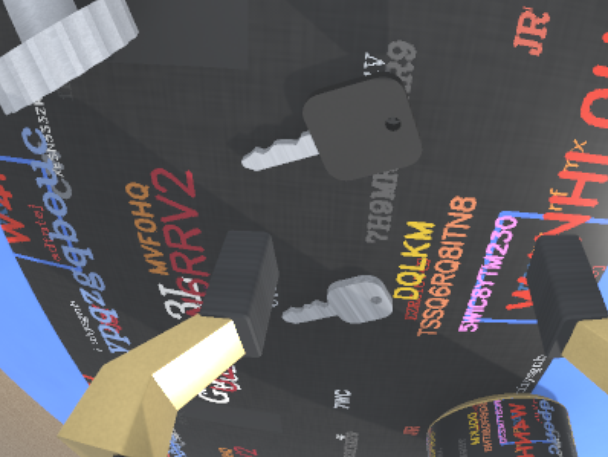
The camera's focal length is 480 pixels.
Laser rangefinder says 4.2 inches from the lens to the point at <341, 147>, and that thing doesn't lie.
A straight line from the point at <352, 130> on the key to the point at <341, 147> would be 0.2 inches long.
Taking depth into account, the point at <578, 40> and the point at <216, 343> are 3.7 inches apart.
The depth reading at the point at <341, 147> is 4.2 inches.
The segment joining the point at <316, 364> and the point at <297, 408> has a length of 1.6 inches.
